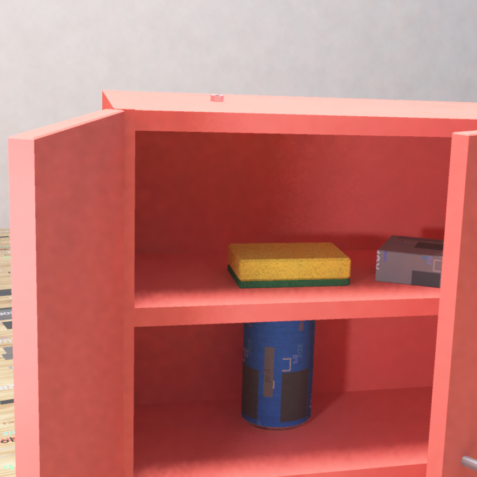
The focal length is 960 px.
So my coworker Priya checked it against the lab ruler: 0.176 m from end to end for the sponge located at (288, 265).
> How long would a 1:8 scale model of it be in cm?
2.2cm
